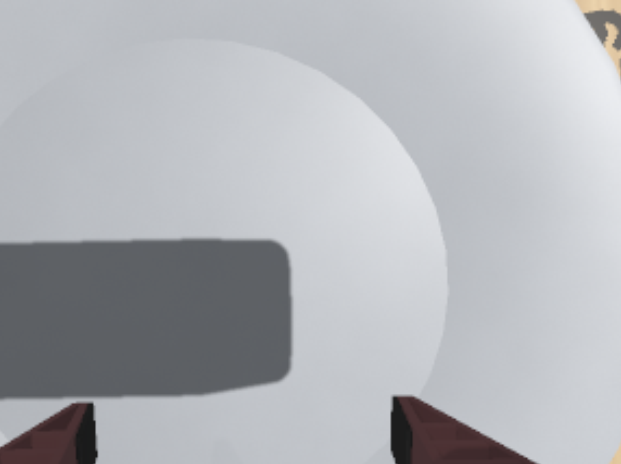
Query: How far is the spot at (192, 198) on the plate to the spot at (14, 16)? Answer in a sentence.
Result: Taking depth into account, the spot at (192, 198) on the plate and the spot at (14, 16) are 6.7 centimeters apart.
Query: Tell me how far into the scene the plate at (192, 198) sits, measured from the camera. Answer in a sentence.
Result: The distance from the camera to the plate at (192, 198) is 23 centimeters.
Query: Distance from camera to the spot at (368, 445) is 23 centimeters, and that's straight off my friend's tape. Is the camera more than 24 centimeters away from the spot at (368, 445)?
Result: no
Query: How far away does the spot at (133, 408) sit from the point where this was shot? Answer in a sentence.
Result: The spot at (133, 408) has a depth from the camera of 22.2 centimeters.
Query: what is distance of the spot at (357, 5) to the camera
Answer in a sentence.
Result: The camera is separated from the spot at (357, 5) by 19.9 centimeters.
